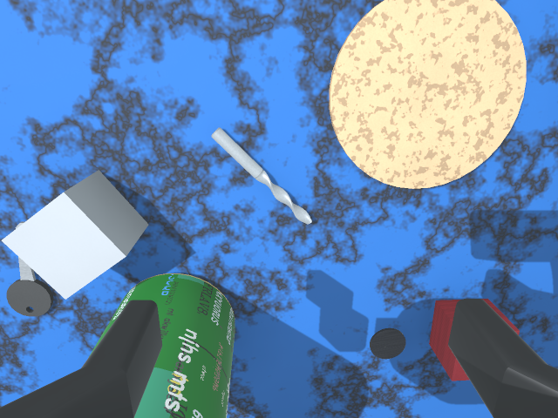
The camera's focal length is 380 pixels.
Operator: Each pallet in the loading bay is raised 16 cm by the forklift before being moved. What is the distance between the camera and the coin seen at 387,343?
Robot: 23.4 cm
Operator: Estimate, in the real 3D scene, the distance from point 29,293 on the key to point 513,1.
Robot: 28.2 cm
